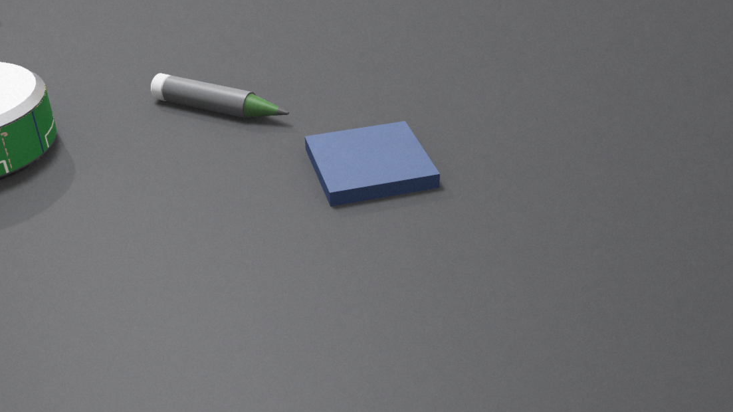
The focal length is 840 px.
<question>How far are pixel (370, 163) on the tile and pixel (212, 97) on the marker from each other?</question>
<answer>Around 114 mm.</answer>
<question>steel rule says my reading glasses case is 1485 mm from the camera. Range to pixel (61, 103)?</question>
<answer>I'd say 511 mm.</answer>
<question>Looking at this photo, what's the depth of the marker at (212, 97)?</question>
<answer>Around 489 mm.</answer>
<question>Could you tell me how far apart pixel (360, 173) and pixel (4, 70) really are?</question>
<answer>Straight line: 209 mm.</answer>
